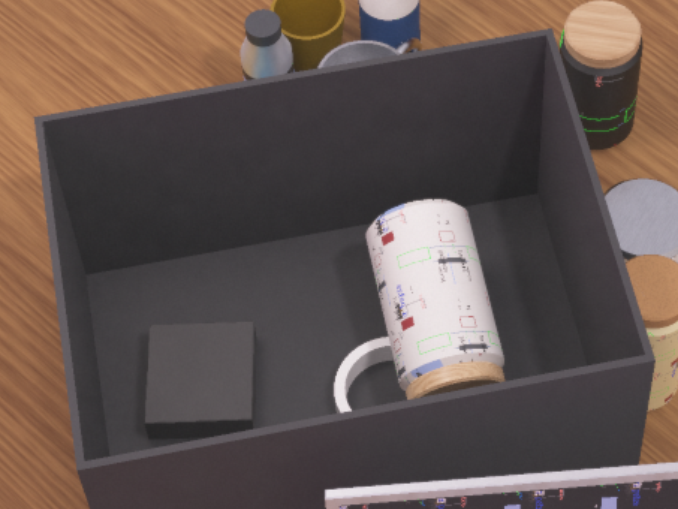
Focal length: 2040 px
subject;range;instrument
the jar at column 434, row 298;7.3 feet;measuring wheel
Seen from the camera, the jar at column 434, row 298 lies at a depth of 7.3 feet.
